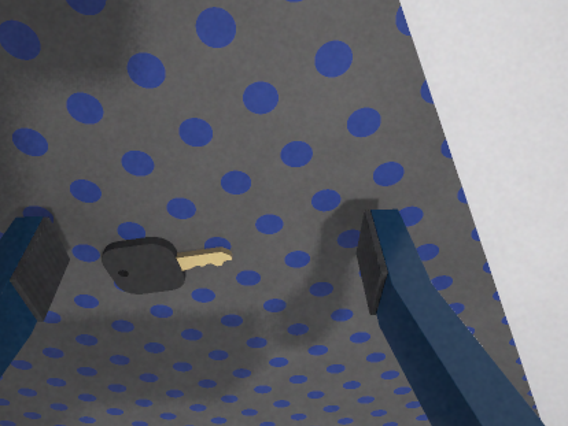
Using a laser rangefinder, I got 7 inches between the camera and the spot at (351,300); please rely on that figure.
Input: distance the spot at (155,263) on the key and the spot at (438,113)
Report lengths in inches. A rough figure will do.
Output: 4 inches
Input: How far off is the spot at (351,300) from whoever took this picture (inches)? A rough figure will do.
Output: 7 inches
